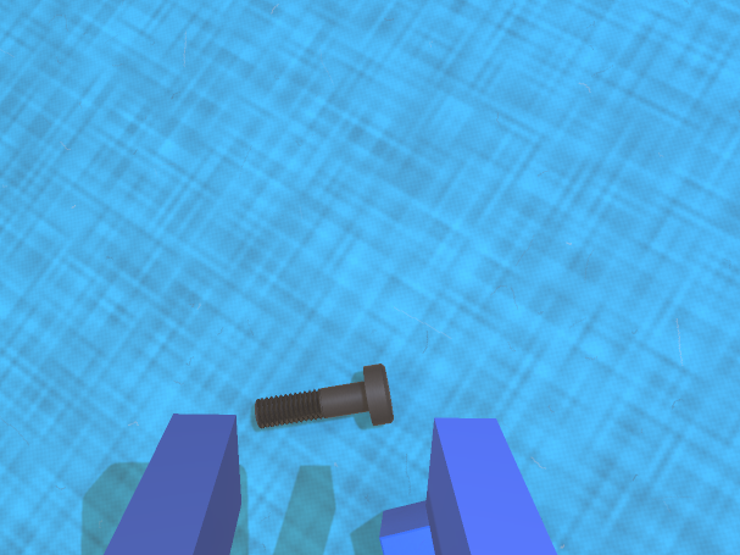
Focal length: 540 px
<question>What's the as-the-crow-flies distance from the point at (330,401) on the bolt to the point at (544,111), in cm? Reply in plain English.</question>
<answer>From the point at (330,401) on the bolt to the point at (544,111) it is 15.2 centimeters.</answer>
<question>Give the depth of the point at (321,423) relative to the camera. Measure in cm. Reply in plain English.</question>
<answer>The range from the camera to the point at (321,423) is 21.7 centimeters.</answer>
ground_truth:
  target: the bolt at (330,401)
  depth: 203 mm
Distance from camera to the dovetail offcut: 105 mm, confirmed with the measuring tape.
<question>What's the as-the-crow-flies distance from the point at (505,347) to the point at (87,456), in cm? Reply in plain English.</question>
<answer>Measured in 3D, the distance from the point at (505,347) to the point at (87,456) is 18 centimeters.</answer>
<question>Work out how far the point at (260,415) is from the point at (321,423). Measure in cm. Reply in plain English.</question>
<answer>The segment joining the point at (260,415) and the point at (321,423) has a length of 2.7 centimeters.</answer>
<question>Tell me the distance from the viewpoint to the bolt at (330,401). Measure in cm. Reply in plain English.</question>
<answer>Along the camera's viewing axis, the bolt at (330,401) is 20.3 centimeters out.</answer>
